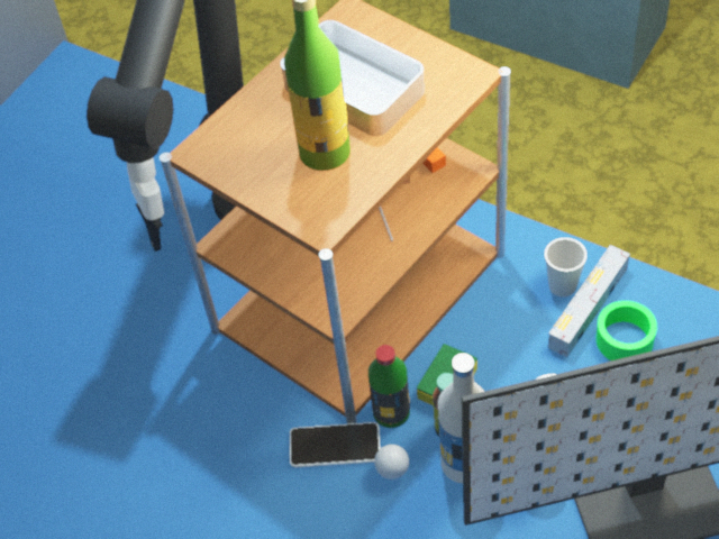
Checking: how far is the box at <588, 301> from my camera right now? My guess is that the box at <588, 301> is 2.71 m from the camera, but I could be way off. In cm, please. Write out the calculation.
Real size ≈ 4.5 cm
Edge pixels: (577, 293), (600, 308)
Apparent size = sqrt((600 - 577)^2 + (308 - 293)^2) = 27 px
Focal length ≈ 1280 px
Distance = focal length * real size / apparent size = 1280 * 4.5 / 27 = 213.3 cm
